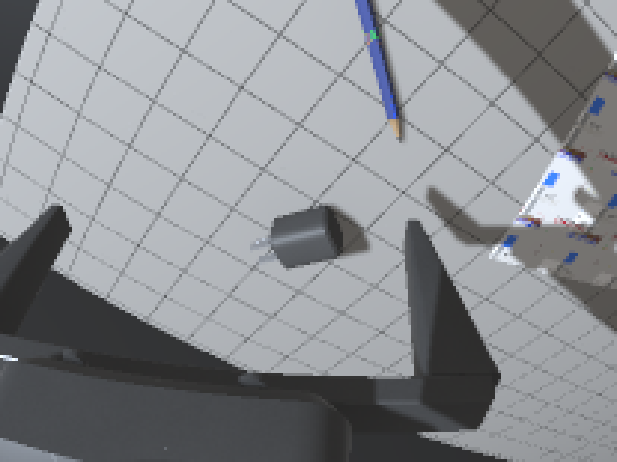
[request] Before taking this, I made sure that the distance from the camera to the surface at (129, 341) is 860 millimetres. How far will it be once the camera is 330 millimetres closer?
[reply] 530 millimetres
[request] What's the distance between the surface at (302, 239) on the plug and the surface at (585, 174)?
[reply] About 268 millimetres
